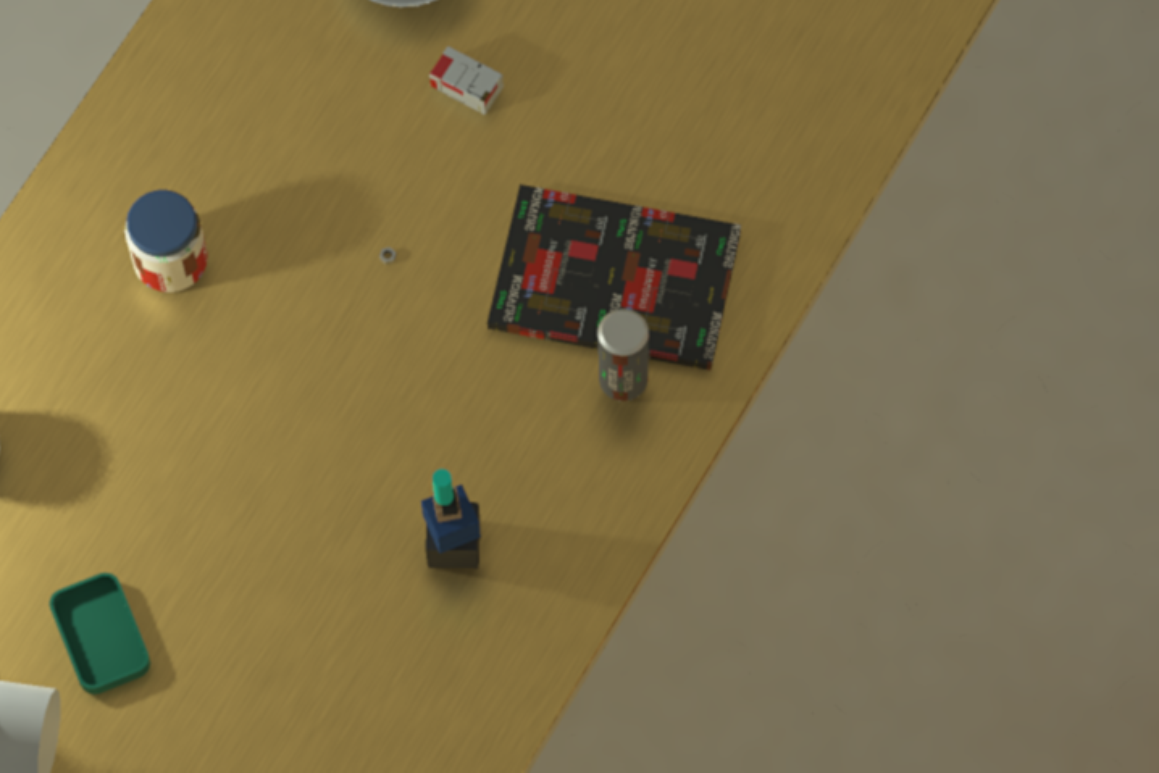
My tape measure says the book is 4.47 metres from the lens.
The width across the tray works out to 0.07 metres.
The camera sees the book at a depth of 4.47 metres.
